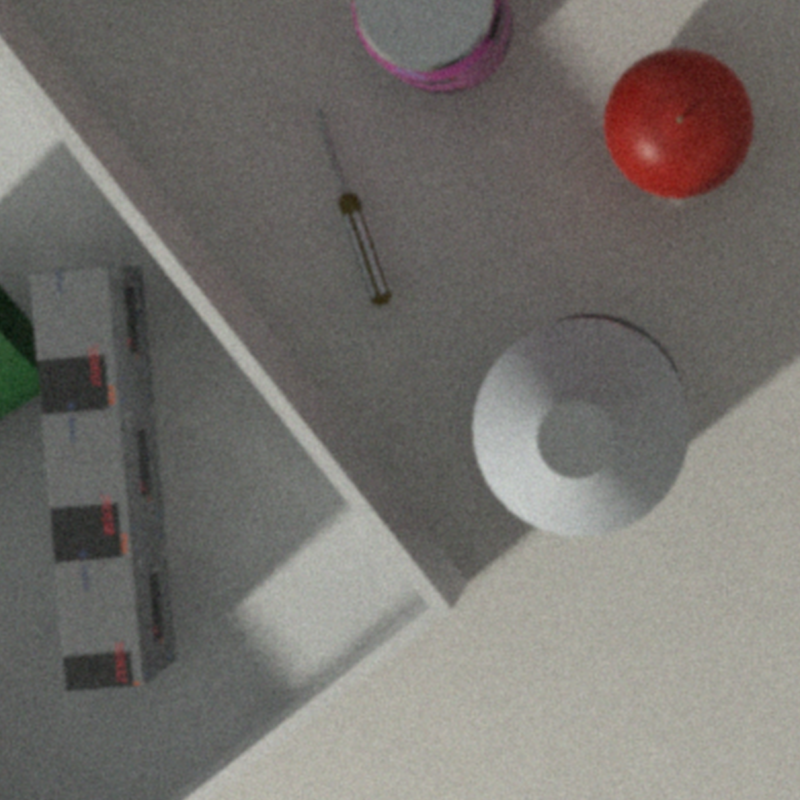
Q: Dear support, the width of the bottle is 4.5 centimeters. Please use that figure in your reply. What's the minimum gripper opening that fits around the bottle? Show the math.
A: Real span ≈ 4.5 cm (your figure)
No estimate is needed, so the answer is 4.5 cm.
